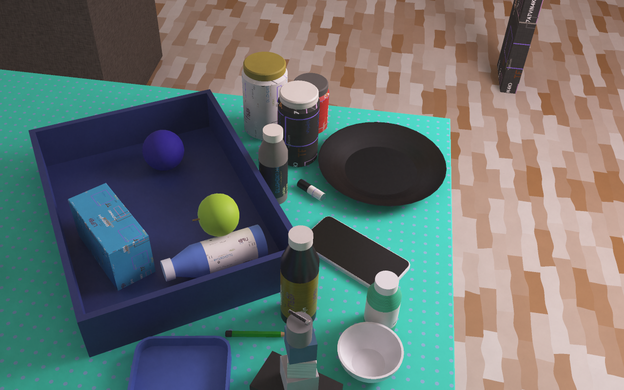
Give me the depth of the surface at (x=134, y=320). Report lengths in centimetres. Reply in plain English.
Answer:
The surface at (x=134, y=320) is at a depth of 83.9 centimeters.
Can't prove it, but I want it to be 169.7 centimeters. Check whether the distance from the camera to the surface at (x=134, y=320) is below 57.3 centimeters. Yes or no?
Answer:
no
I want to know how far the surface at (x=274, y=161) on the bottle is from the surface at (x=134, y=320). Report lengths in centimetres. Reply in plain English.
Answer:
A string stretched from the surface at (x=274, y=161) on the bottle to the surface at (x=134, y=320) would measure 30.9 centimeters.
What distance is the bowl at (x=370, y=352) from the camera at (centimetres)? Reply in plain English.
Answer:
The bowl at (x=370, y=352) has a depth from the camera of 86.3 centimeters.
